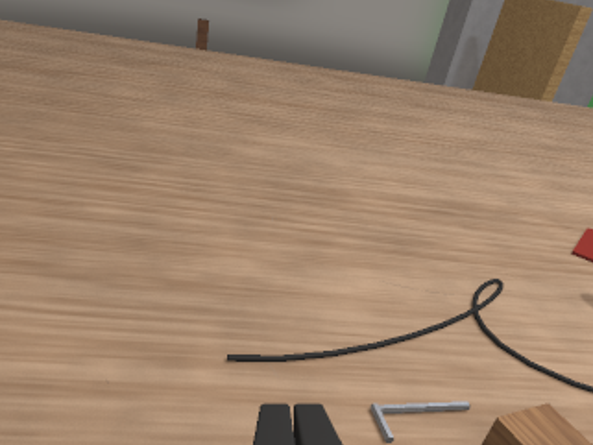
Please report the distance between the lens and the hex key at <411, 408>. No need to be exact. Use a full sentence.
Seen from the camera, the hex key at <411, 408> lies at a depth of 24 cm.

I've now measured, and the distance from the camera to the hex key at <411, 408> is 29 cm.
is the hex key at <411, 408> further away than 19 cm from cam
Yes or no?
yes

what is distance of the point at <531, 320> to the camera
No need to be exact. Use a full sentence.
Measured from the camera, the point at <531, 320> is 41 cm away.

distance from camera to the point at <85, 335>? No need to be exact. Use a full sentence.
The depth of the point at <85, 335> is 29 cm.

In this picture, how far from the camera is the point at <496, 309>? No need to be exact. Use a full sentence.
In camera coordinates, the point at <496, 309> has a depth of 41 cm.

